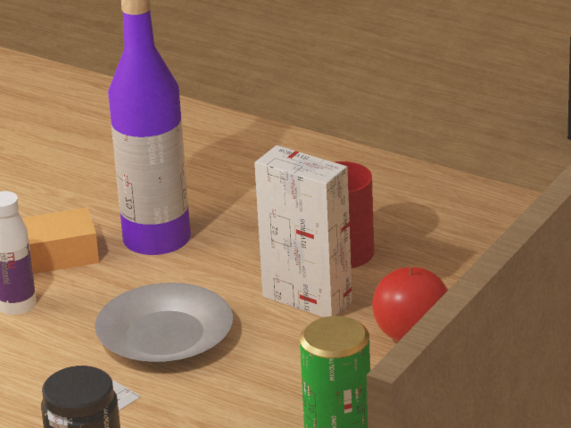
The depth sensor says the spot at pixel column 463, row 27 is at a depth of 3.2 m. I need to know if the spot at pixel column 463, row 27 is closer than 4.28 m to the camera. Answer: Yes
